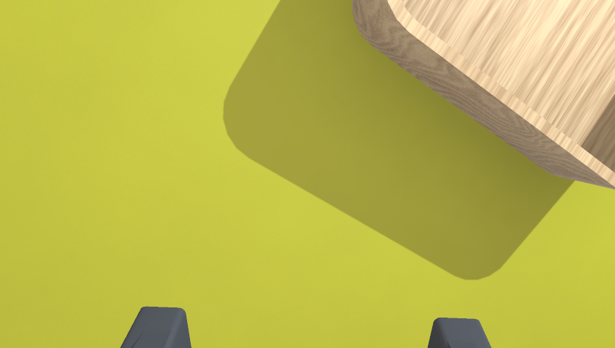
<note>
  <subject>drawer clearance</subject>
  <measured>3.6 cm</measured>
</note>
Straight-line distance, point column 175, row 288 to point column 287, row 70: 8.6 cm.
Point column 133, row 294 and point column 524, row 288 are 15.6 cm apart.
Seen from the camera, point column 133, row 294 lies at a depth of 13.9 cm.
